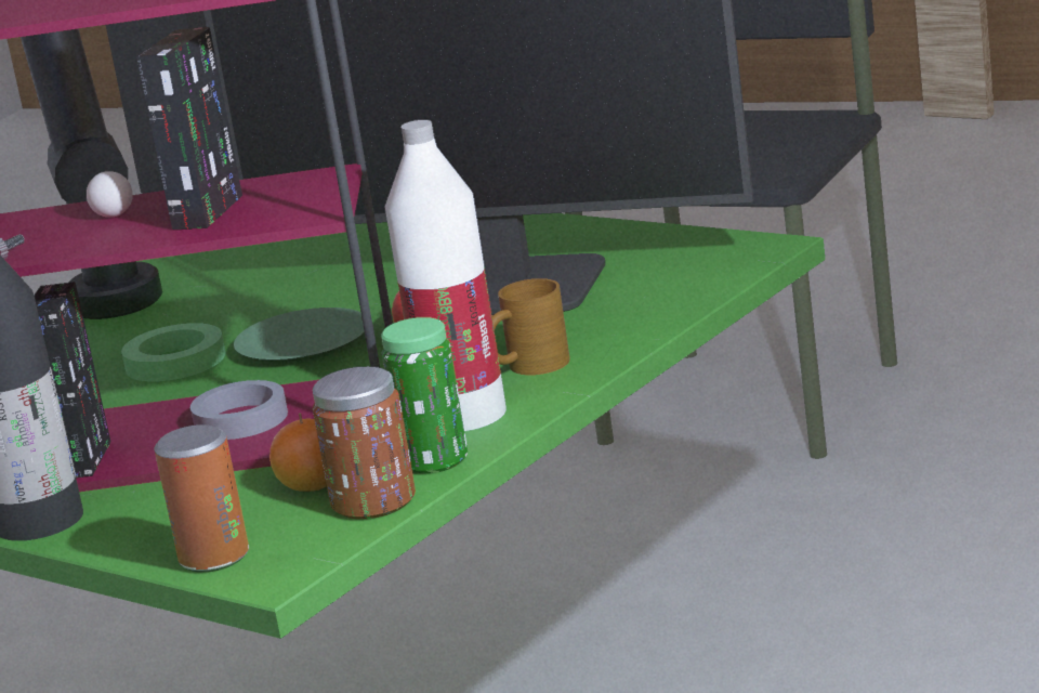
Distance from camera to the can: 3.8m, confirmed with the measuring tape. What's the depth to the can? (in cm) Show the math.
Depth = 380.0 cm (from the question)
No estimate is needed, so the answer is 380.0 cm.
